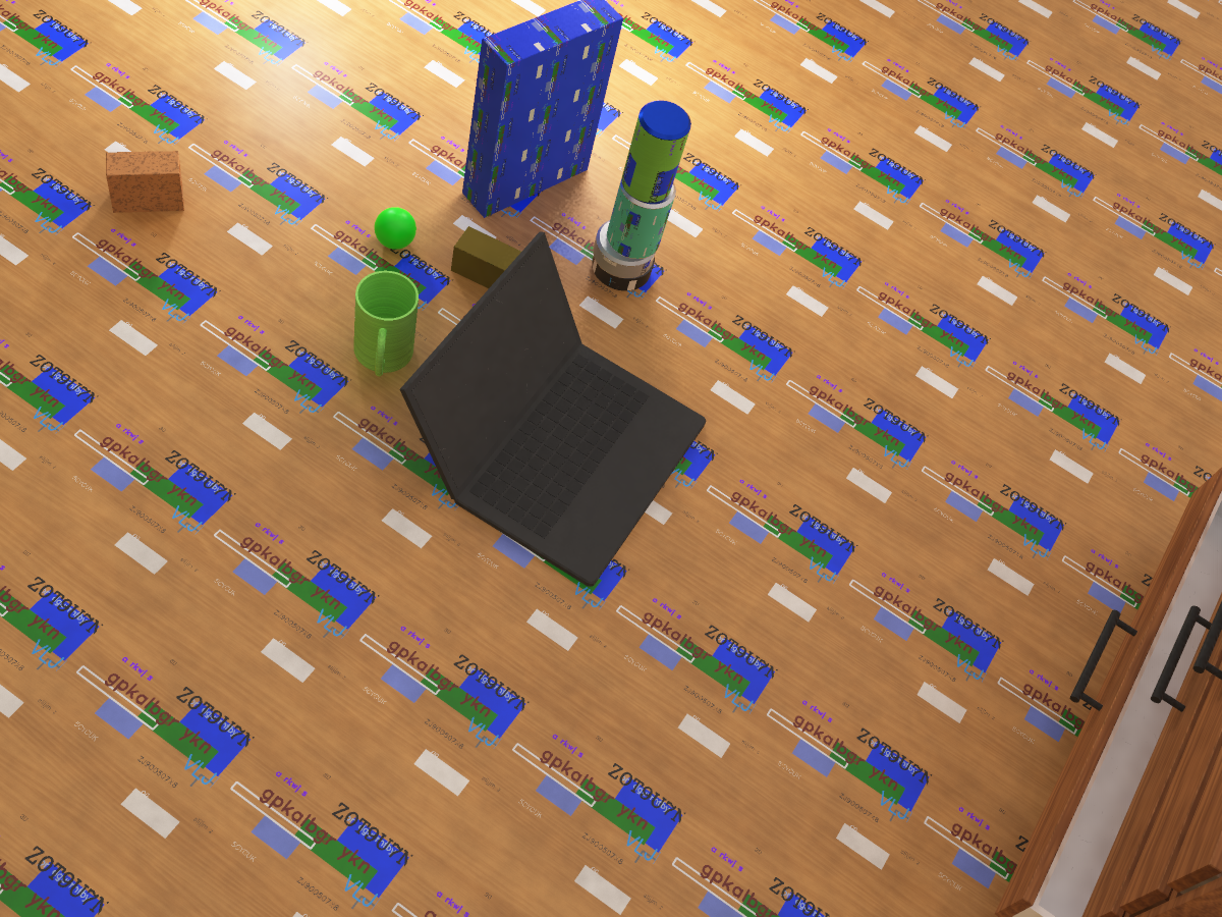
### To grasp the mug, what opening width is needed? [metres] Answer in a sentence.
My estimate is 0.08m.

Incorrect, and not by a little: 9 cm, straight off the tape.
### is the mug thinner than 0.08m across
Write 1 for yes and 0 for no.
0

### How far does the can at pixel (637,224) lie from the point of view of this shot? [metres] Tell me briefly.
Depth: 2.12m.

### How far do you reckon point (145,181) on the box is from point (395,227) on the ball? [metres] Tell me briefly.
0.39m

